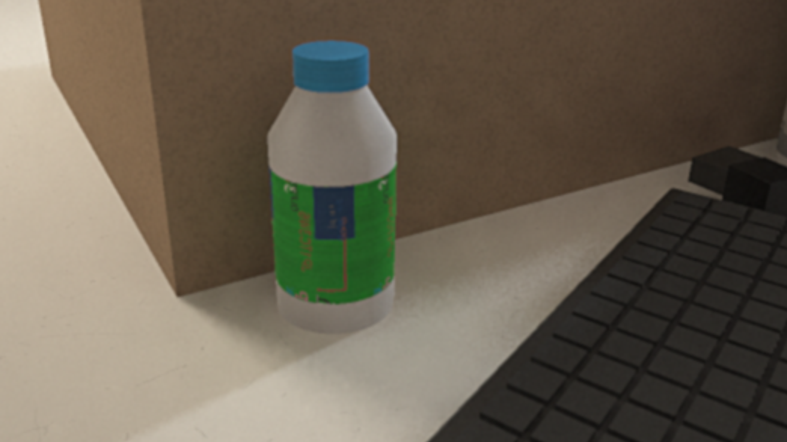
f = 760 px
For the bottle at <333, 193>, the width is 5.1 cm.
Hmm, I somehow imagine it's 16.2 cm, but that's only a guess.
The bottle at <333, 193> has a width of 5.1 cm.
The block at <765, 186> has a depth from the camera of 41 cm.
